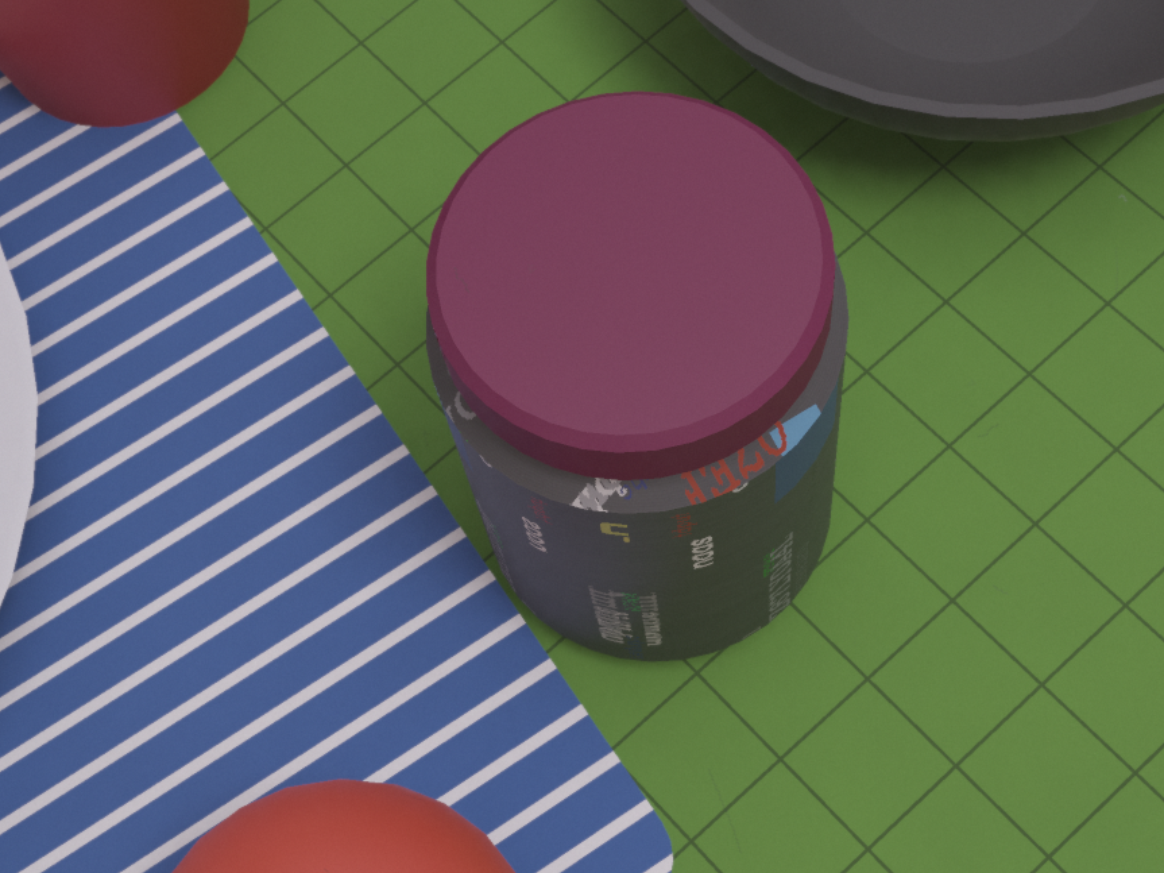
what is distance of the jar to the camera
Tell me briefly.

The depth of the jar is 29.7 centimetres.

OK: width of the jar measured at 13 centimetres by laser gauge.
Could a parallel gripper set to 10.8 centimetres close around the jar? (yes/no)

no

